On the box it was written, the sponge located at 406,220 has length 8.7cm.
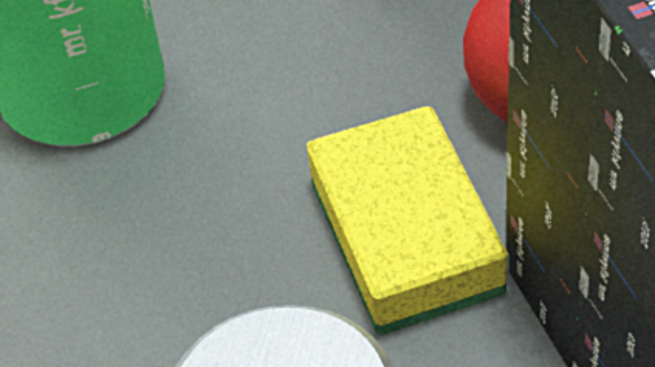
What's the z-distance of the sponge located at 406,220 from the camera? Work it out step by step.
True size ≈ 8.7 cm (as stated)
Edge pixels: (368, 124), (449, 312)
Apparent size = √((449 - 368)² + (312 - 124)²) = 205 px
Focal length ≈ 1580 px
Depth = focal length × true size / apparent size = 1580 × 8.7 / 205 = 67.1 cm
